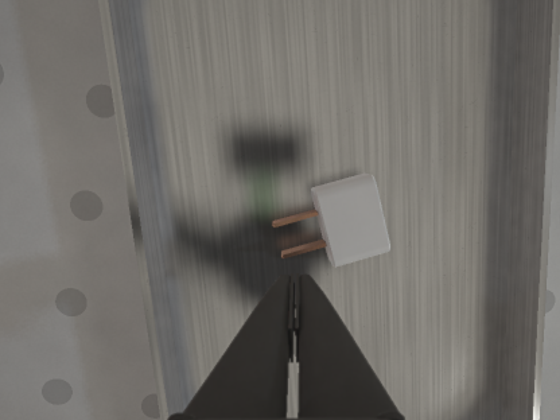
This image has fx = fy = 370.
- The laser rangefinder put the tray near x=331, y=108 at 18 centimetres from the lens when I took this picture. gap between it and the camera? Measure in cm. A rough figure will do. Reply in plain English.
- Along the camera's viewing axis, the tray near x=331, y=108 is 18 centimetres out.
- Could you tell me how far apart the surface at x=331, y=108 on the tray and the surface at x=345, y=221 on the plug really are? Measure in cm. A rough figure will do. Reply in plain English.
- From the surface at x=331, y=108 on the tray to the surface at x=345, y=221 on the plug it is 6 centimetres.
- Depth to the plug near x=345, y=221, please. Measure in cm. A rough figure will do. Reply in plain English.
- The range from the camera to the plug near x=345, y=221 is 17 centimetres.
